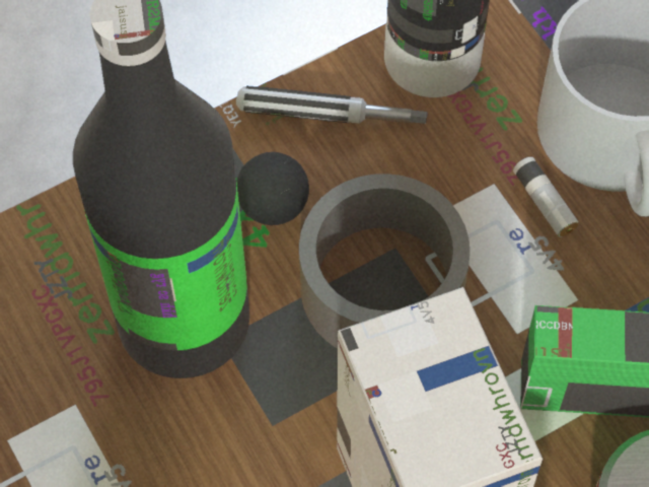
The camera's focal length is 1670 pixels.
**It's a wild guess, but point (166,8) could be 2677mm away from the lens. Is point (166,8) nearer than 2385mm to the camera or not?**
Yes

